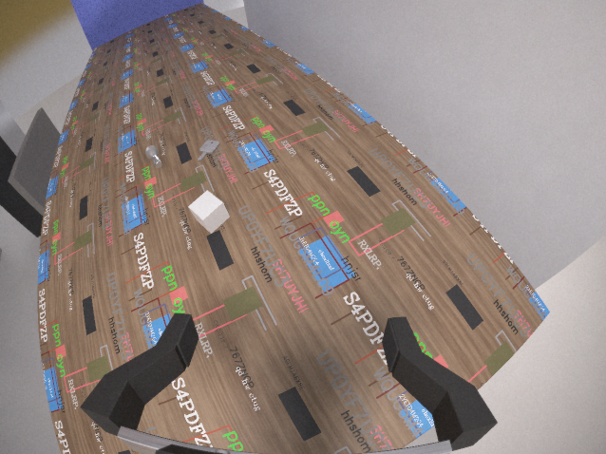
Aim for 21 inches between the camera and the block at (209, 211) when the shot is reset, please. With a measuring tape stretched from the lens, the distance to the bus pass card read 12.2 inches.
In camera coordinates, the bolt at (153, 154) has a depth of 16.7 inches.
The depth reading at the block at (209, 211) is 13 inches.
